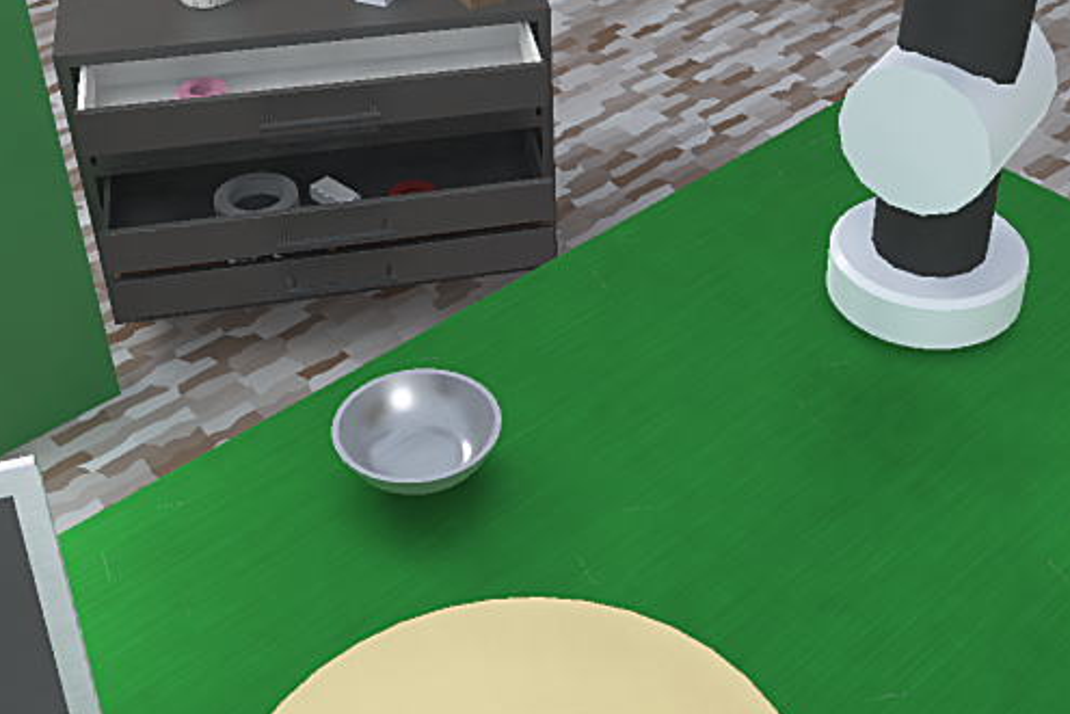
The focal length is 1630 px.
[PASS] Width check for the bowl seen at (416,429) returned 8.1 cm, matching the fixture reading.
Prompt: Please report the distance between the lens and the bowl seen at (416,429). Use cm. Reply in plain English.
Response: Depth: 83.7 cm.

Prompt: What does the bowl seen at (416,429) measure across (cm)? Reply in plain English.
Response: 8.1 cm

